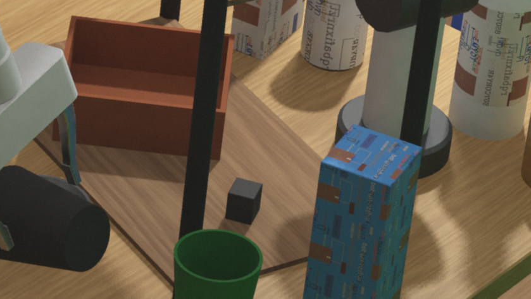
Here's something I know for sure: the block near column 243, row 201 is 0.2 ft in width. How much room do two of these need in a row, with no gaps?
0.4 ft.
